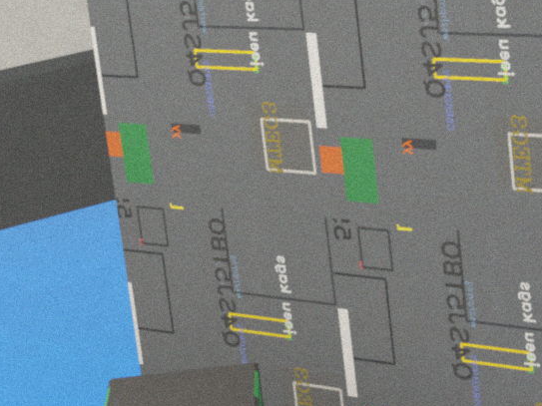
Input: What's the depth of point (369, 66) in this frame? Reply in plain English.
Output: It's 616 mm away.
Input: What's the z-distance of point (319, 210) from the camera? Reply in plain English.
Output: Roughly 644 mm from the viewpoint.
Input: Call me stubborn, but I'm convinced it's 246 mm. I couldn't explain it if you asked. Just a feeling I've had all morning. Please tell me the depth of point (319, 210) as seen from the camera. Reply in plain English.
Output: The depth is 644 mm.
